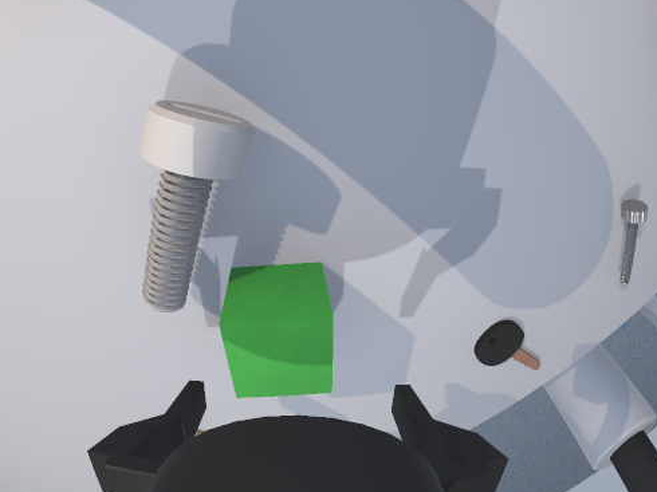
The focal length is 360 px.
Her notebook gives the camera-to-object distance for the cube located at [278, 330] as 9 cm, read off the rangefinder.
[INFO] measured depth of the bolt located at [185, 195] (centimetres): 8
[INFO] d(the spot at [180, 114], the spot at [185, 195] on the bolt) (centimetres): 2
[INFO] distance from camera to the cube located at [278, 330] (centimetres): 9
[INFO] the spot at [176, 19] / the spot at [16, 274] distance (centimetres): 11
